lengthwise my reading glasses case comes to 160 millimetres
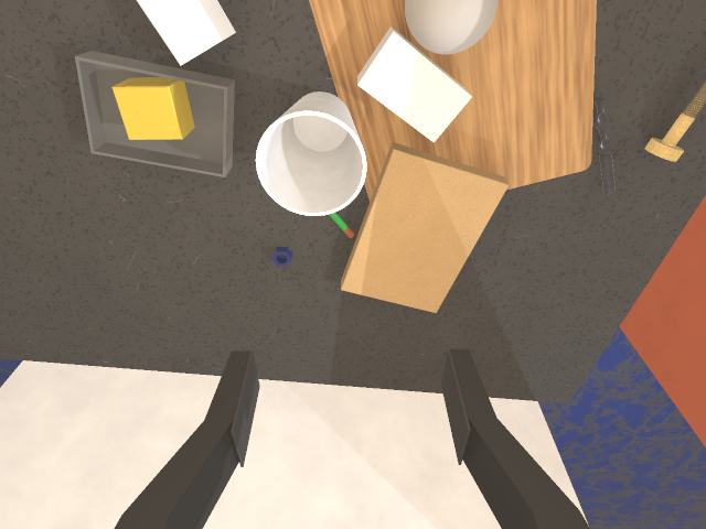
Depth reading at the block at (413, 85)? 346 millimetres
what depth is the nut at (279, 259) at 482 millimetres
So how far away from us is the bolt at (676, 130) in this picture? 379 millimetres
